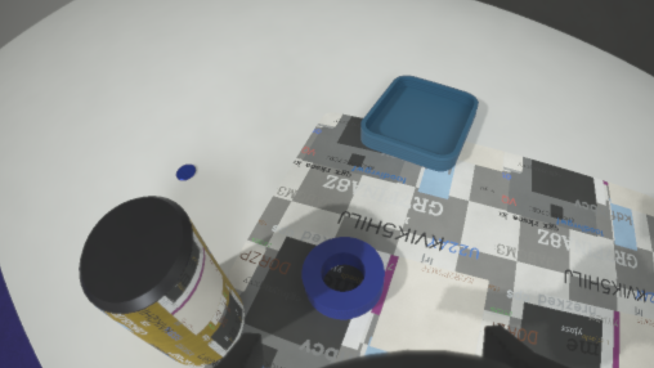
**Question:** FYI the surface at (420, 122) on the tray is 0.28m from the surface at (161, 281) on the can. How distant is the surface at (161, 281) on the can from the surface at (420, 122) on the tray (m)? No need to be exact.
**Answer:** 0.28

